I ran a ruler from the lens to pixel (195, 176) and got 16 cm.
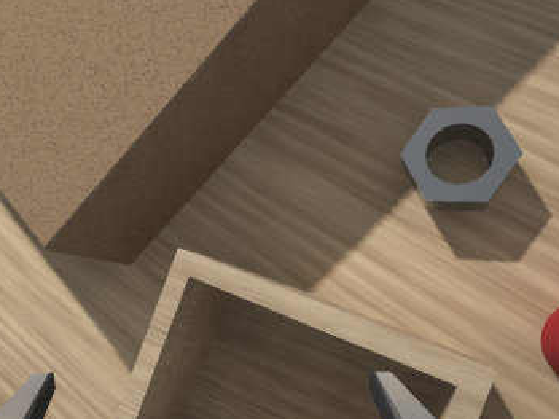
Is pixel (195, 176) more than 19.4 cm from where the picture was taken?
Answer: No.
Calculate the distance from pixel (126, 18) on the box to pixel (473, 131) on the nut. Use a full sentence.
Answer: Measured in 3D, the distance from pixel (126, 18) on the box to pixel (473, 131) on the nut is 9.2 cm.
